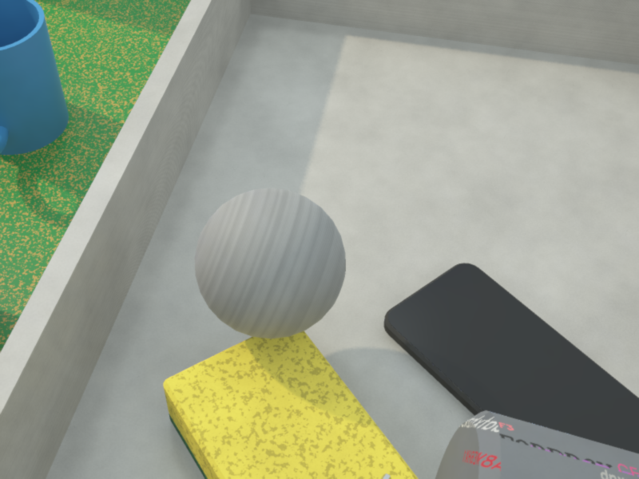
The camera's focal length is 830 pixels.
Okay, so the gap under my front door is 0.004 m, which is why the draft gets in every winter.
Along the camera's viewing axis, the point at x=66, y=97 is 0.592 m out.
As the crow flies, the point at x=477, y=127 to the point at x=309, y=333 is 0.214 m.
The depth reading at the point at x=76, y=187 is 0.531 m.
